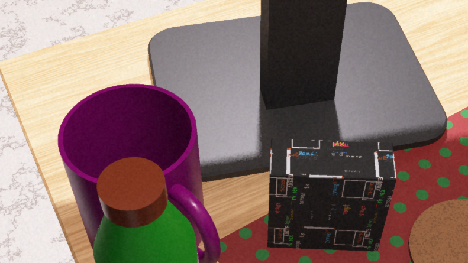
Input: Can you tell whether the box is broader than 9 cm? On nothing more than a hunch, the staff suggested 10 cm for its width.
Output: no
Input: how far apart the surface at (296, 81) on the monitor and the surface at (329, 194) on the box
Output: approx. 13 cm
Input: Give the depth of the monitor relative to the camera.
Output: approx. 53 cm
